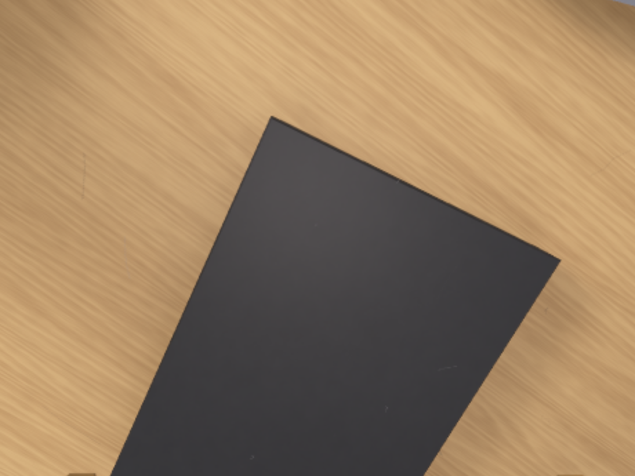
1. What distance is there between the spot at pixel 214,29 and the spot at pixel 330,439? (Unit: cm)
The vector from the spot at pixel 214,29 to the spot at pixel 330,439 has a length of 17.9 centimetres.
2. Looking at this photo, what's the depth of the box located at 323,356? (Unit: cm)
The range from the camera to the box located at 323,356 is 22.8 centimetres.
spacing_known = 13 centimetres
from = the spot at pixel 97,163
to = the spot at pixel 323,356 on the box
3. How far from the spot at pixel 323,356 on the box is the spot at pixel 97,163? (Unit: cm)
The segment joining the spot at pixel 323,356 on the box and the spot at pixel 97,163 has a length of 13 centimetres.
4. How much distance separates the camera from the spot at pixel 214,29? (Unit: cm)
The range from the camera to the spot at pixel 214,29 is 22.6 centimetres.
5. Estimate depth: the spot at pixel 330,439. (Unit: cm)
The depth at the spot at pixel 330,439 is 24.2 centimetres.
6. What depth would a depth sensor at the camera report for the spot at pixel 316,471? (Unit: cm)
The camera sees the spot at pixel 316,471 at a depth of 24.6 centimetres.
